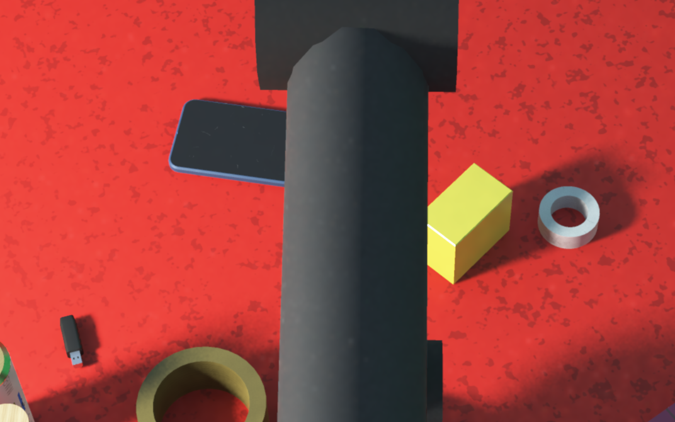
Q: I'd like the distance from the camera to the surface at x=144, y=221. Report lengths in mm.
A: 1608 mm.
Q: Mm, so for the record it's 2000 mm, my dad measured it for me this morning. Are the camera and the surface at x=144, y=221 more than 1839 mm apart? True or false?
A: True.
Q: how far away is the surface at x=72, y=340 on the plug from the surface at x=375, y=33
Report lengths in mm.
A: 789 mm.
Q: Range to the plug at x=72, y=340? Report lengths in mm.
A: 1905 mm.
